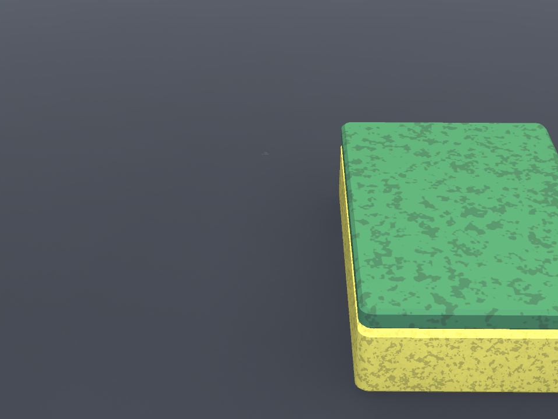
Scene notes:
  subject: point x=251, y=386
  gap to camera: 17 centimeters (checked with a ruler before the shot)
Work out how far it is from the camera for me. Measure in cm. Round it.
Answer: 17 centimeters.
